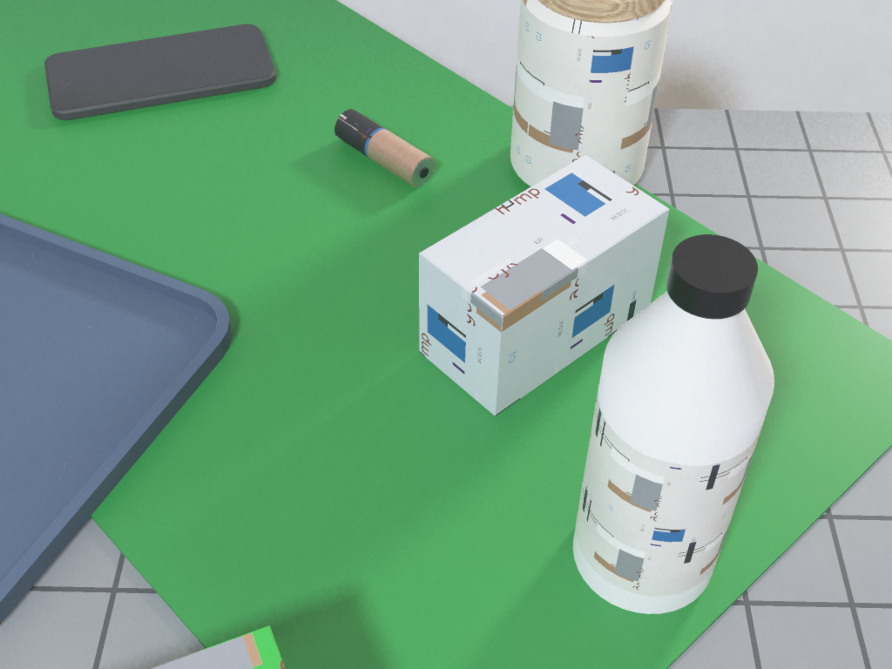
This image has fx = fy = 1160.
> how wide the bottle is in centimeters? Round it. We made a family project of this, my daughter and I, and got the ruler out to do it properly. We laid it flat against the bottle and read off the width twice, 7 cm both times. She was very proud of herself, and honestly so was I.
No need to estimate: it's 7 cm.
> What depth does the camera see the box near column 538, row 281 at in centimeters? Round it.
The depth is 62 cm.
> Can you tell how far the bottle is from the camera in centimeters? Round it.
48 cm.
